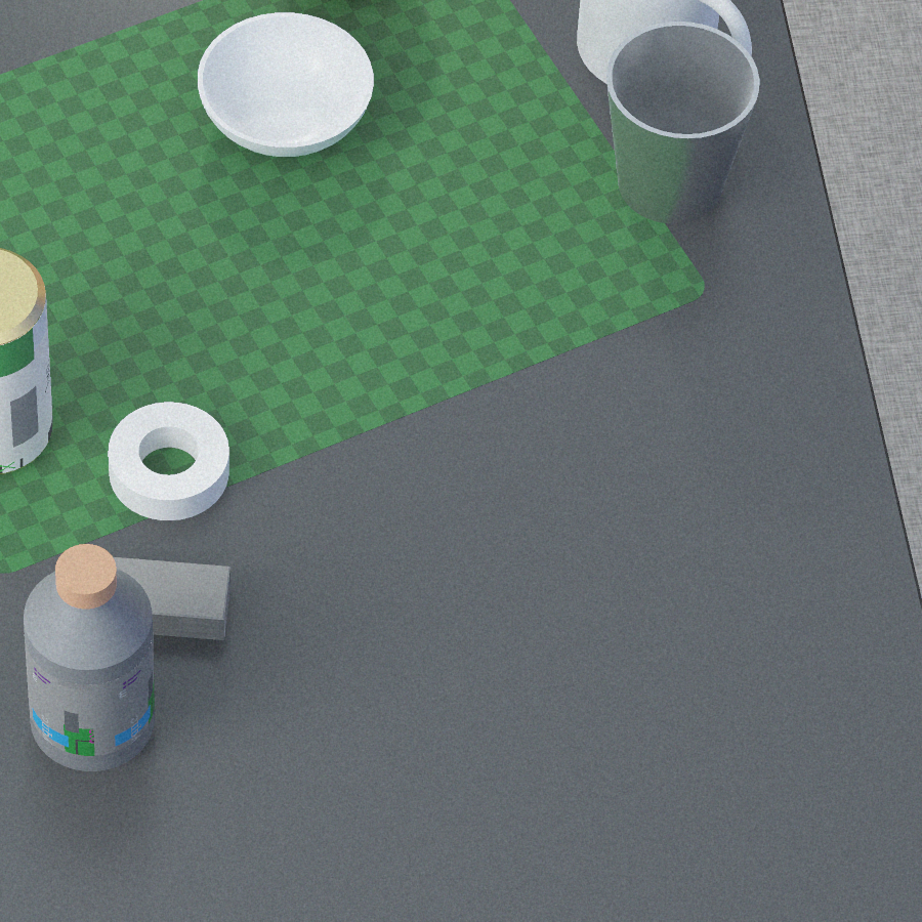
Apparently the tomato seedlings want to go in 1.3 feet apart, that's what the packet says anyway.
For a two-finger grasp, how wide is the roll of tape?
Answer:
0.2 feet
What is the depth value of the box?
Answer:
7.9 feet
